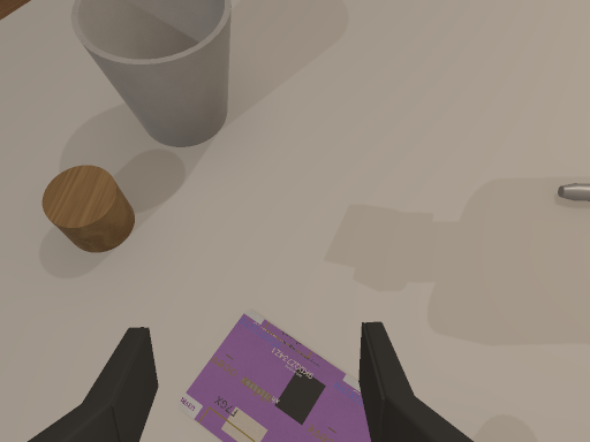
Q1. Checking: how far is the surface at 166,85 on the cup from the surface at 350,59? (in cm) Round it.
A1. Just about 14 cm.

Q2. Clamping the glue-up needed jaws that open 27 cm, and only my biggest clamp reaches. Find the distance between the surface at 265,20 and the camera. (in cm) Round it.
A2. Estimated at 32 cm.

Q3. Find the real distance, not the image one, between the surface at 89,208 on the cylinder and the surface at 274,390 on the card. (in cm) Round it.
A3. The distance is about 12 cm.

